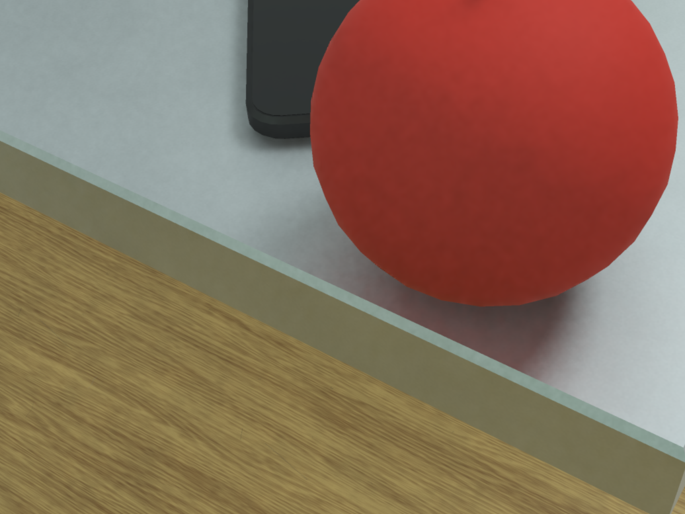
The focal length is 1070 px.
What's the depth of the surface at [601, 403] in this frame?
23.8 centimeters.

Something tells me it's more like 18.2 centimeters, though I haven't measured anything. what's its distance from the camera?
It's about 23.8 centimeters away.

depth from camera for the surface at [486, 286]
Its depth is about 22.6 centimeters.

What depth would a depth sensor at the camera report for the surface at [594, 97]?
It's roughly 20.7 centimeters from the lens.

